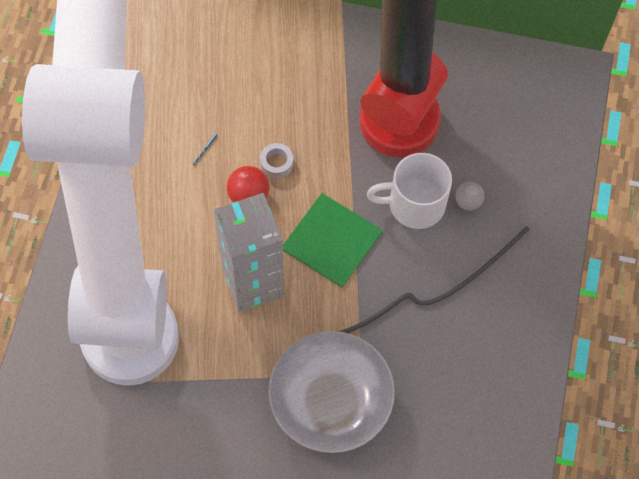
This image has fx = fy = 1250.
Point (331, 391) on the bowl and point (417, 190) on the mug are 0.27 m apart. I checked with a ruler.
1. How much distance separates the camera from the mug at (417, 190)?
The camera is 1.5 m from the mug at (417, 190).
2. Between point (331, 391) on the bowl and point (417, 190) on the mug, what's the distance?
It's 0.27 m, as stated.
